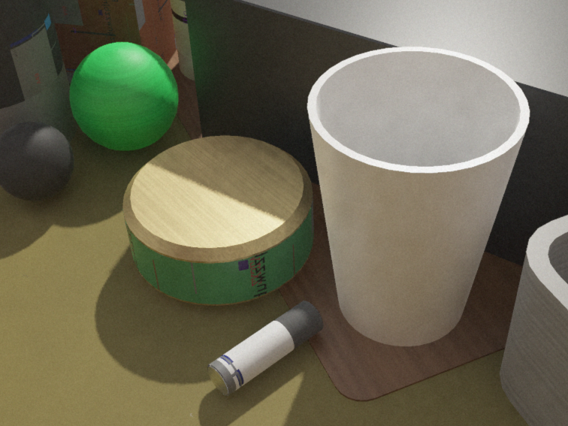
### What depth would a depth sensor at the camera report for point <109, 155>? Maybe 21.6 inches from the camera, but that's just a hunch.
Close to 17.7 inches.

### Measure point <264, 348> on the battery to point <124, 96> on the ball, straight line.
Roughly 6.2 inches.

